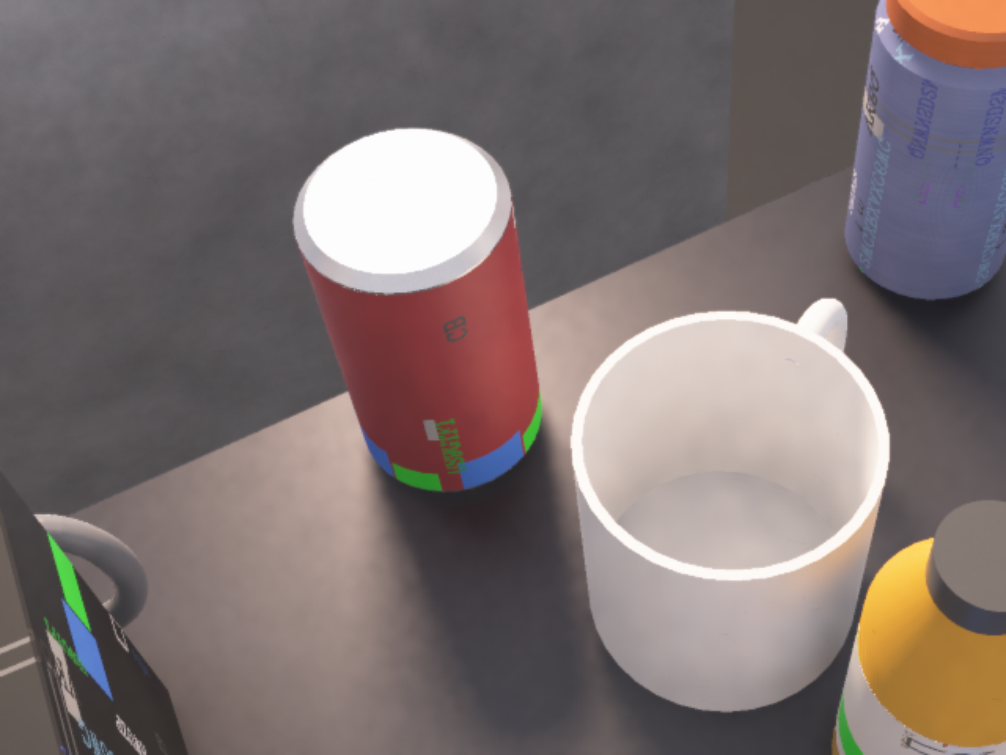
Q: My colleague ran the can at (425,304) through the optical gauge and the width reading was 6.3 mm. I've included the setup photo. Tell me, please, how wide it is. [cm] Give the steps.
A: 6.3 mm can't be right, so I'll go by the picture.
Depth ≈ 44.4 cm
Edges: (331, 342), (522, 278)
Span in pixels = √((522 − 331)² + (342 − 278)²) = 201 px
Focal length ≈ 1410 px
Actual span = depth × span in pixels ÷ focal length = 44.4 × 201 ÷ 1410 = 6.3 cm
